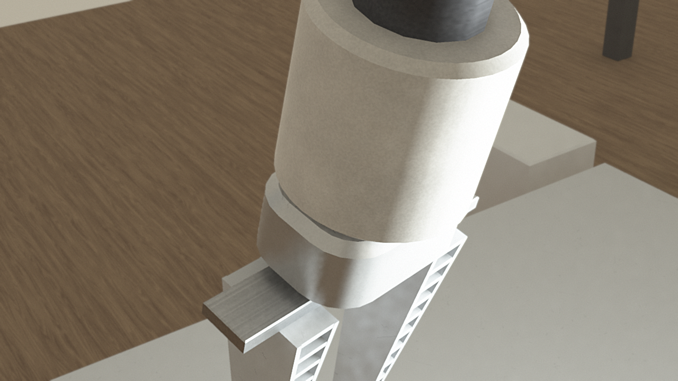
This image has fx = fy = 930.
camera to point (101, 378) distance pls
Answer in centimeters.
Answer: 96 cm.
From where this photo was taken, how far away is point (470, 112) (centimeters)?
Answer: 25 cm.
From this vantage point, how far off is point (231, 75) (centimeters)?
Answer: 346 cm.
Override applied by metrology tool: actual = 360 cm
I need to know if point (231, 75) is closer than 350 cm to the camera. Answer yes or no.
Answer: No.
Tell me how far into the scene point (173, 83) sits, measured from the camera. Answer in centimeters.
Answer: 355 cm.
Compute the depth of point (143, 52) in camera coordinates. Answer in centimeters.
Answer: 385 cm.
